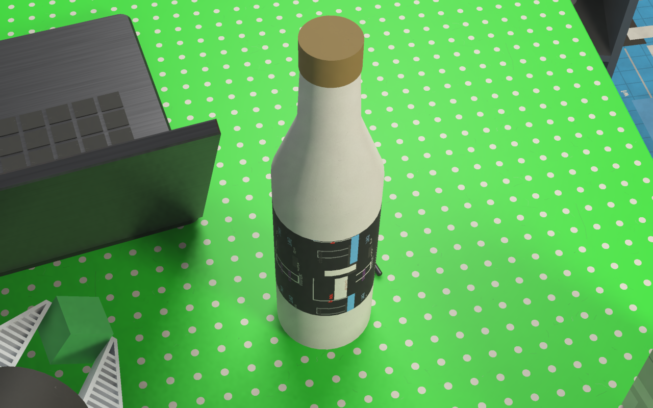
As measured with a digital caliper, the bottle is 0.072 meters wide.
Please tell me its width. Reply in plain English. 0.072 meters wide.
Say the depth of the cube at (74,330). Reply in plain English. The depth is 0.599 meters.
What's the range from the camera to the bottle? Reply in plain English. The camera is 0.599 meters from the bottle.
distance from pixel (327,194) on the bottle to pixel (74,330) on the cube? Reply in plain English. I get 0.179 meters.
